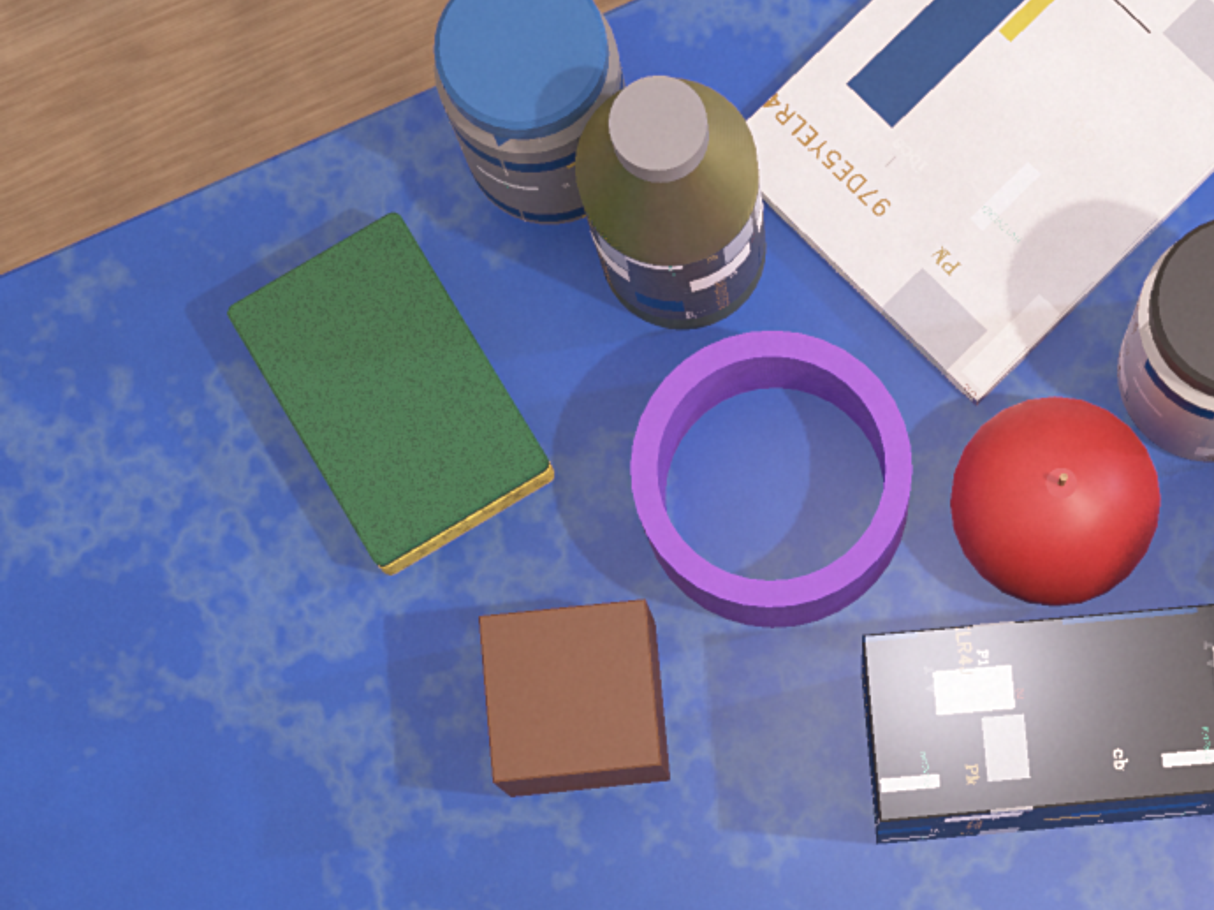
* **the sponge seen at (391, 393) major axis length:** 4.3 inches
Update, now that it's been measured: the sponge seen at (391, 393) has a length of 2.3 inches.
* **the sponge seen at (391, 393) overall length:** 2.3 inches
